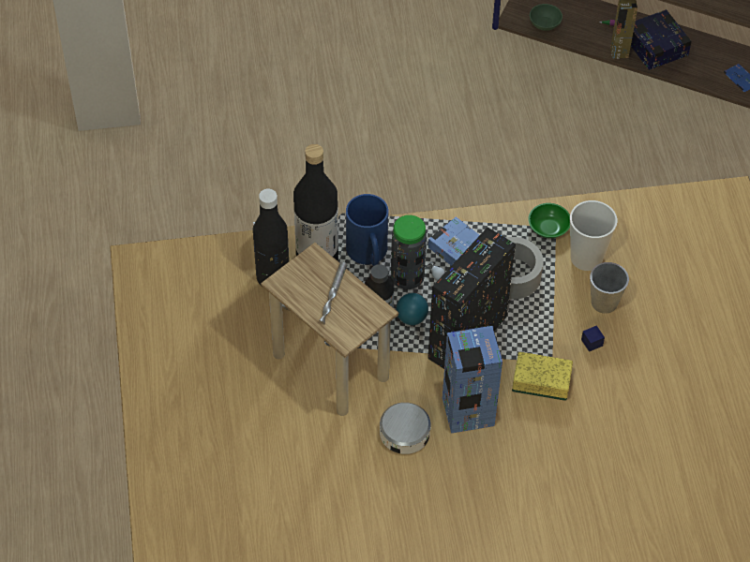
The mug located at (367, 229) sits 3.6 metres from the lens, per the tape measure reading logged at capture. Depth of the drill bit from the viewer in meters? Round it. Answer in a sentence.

It's 3.4 metres away.

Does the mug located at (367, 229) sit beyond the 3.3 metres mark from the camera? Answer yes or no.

yes

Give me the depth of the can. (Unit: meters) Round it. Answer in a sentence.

It's 3.4 metres away.

